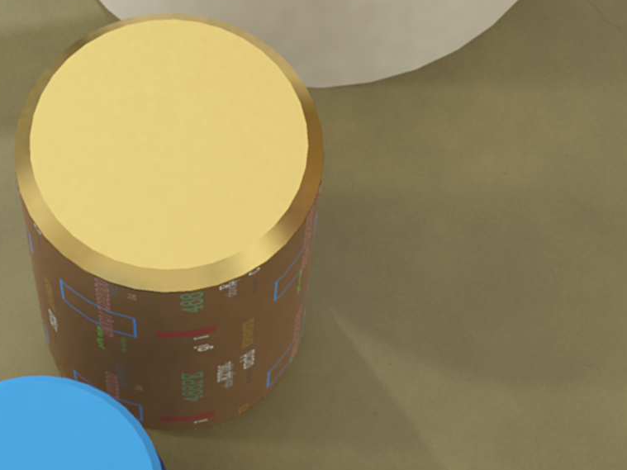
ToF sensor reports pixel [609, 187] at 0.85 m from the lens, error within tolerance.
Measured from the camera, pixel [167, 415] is 0.78 m away.
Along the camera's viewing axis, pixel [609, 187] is 0.85 m out.
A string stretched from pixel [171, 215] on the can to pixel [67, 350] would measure 0.11 m.
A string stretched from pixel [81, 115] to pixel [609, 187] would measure 0.25 m.
